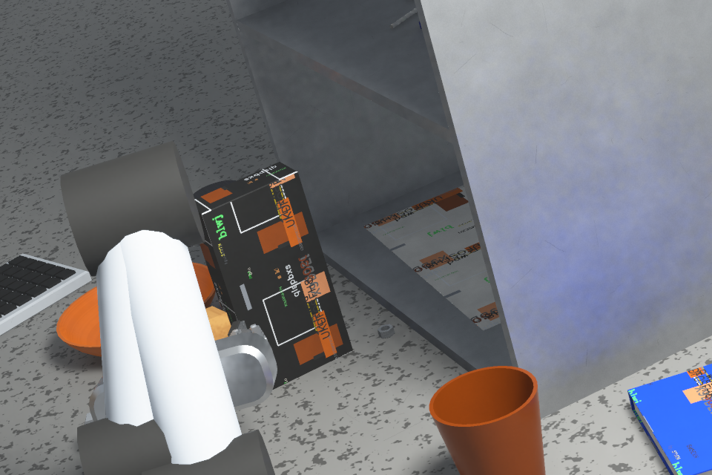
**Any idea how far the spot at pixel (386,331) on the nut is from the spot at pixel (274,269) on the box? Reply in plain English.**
My estimate is 12.5 centimetres.

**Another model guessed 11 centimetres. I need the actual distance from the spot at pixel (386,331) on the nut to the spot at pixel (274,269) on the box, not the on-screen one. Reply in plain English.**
Approximately 12.5 centimetres.

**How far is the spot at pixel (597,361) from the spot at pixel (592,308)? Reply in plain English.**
The distance is about 4.6 centimetres.

